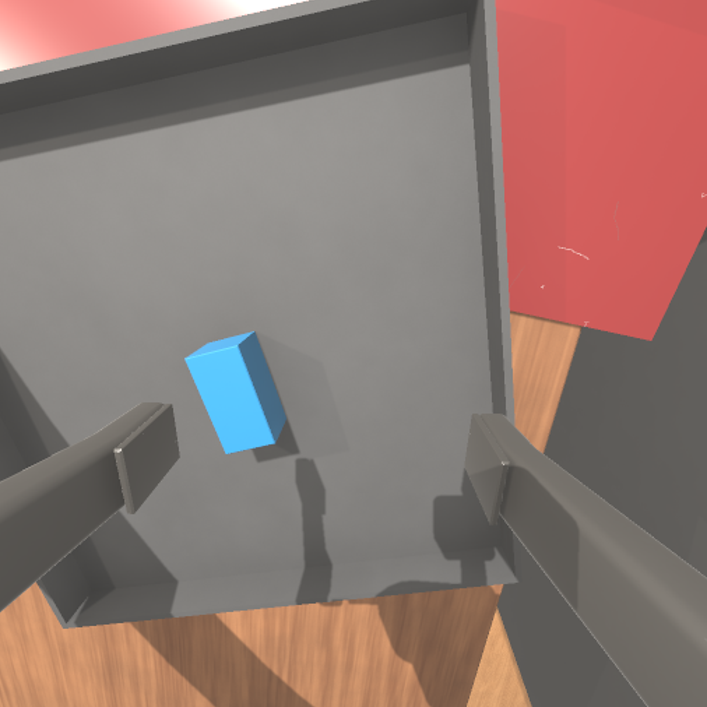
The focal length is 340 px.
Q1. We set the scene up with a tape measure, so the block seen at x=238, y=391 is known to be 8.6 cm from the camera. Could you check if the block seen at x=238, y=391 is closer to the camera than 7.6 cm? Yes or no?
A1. no

